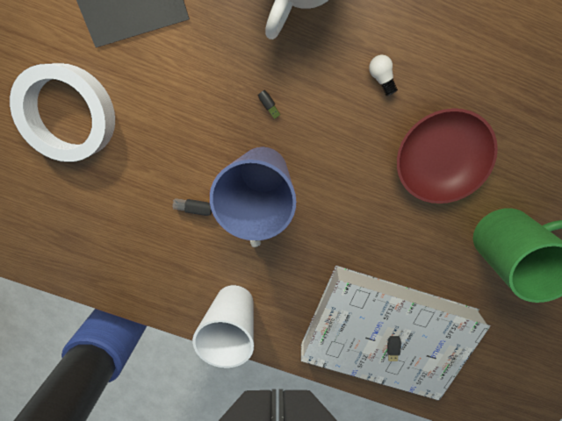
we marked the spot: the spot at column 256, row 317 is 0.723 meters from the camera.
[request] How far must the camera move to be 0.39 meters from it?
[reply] 0.333 meters
